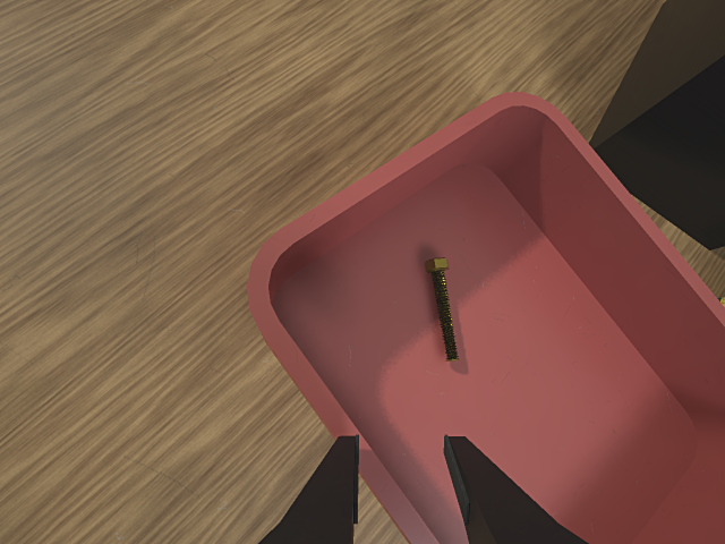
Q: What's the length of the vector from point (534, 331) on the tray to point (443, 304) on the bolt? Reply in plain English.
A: They're about 4.7 cm apart.
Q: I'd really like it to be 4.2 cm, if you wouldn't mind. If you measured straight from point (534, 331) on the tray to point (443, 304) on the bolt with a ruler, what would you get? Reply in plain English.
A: Just about 4.7 cm.
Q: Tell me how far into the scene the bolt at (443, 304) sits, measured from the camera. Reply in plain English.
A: It's about 16.7 cm away.
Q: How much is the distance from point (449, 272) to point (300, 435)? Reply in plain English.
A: The distance is about 9.2 cm.
